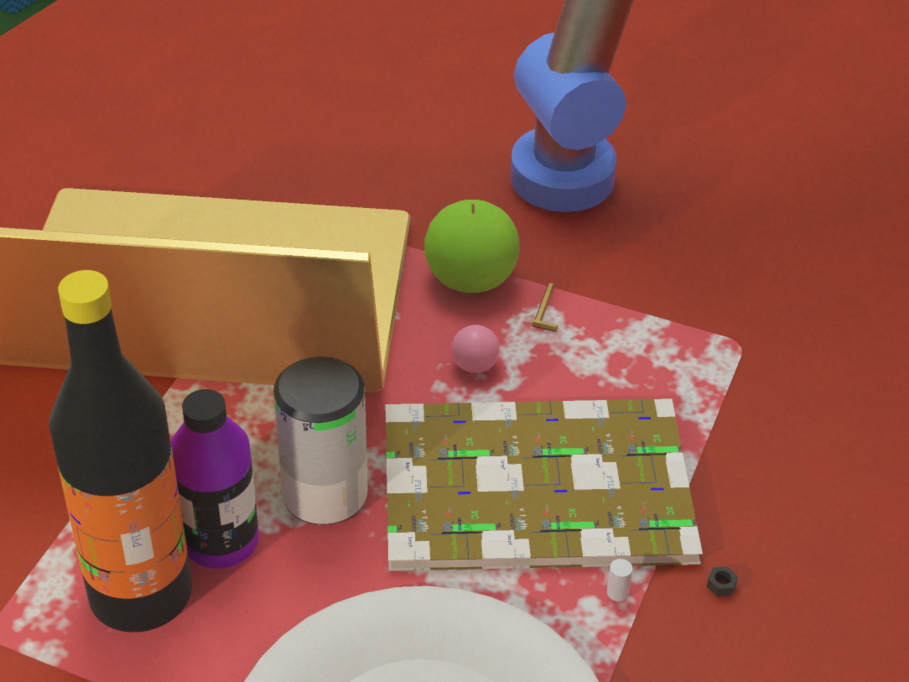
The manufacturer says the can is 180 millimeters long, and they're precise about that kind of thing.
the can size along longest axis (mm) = 180
